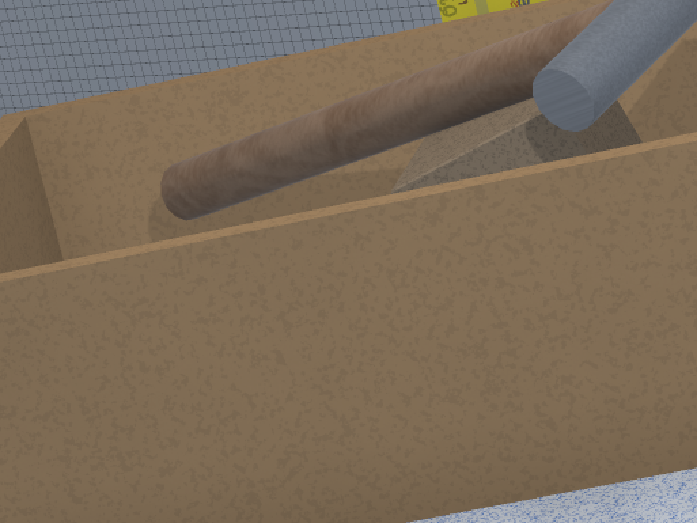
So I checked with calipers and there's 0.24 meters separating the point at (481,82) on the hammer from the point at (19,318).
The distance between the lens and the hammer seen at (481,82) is 1.97 meters.
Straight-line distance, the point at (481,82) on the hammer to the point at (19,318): 0.24 meters.
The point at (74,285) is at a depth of 1.88 meters.
